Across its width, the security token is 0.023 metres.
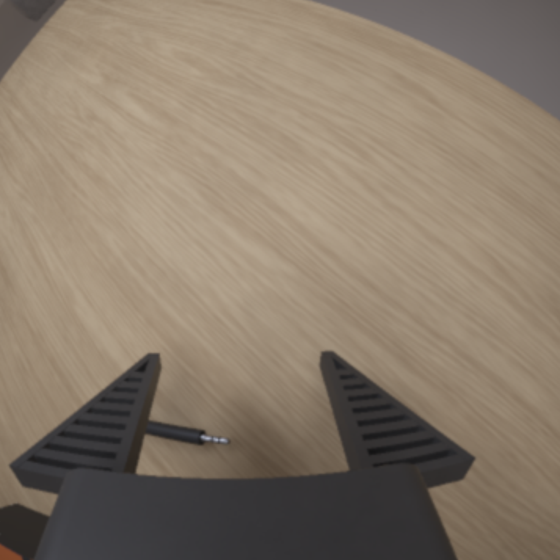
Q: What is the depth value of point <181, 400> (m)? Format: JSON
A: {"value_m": 0.173}
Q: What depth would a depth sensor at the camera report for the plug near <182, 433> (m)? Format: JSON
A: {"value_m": 0.162}
